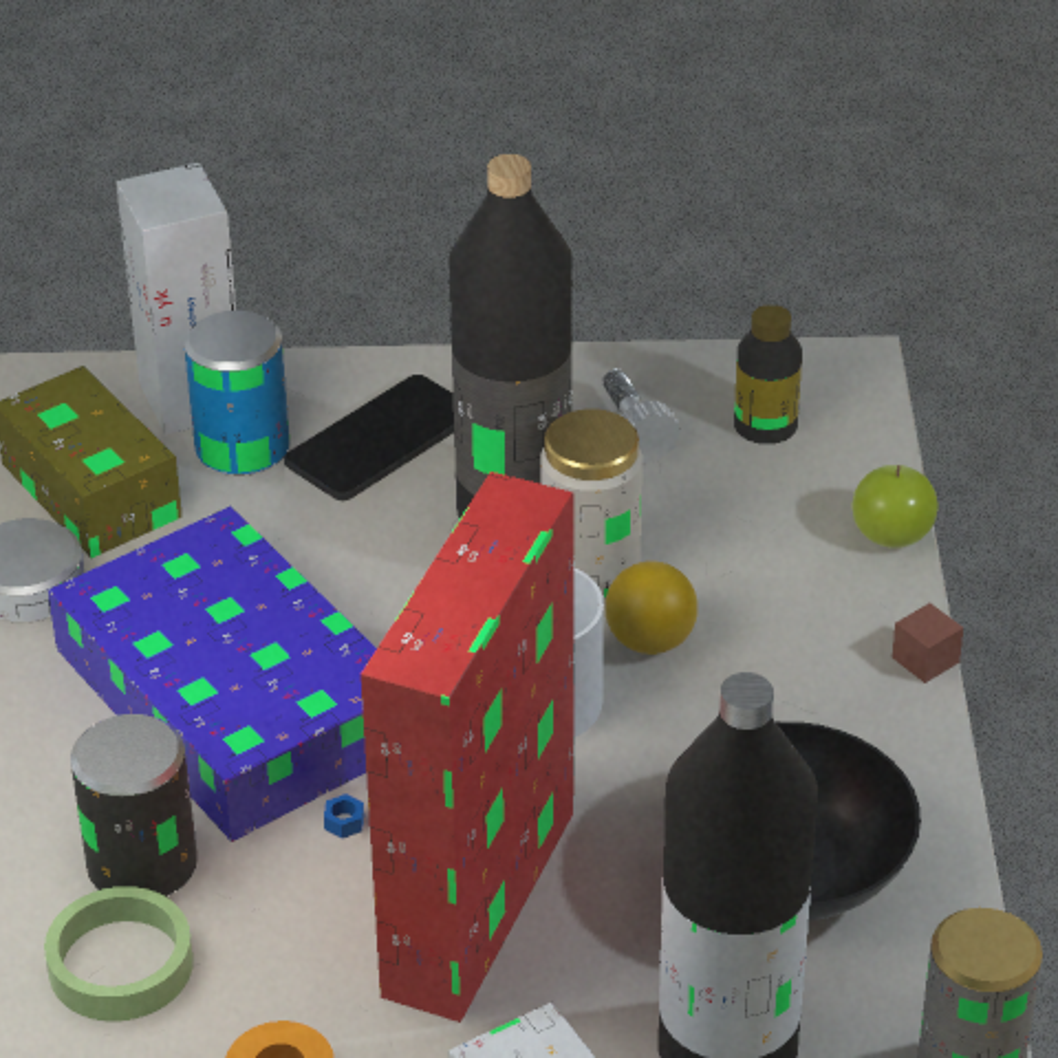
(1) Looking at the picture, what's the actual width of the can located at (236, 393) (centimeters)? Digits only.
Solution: 7
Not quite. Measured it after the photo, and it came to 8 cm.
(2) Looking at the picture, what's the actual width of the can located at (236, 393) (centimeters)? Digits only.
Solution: 8
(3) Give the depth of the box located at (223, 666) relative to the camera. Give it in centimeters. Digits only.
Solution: 235
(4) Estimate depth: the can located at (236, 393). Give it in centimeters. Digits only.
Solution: 256
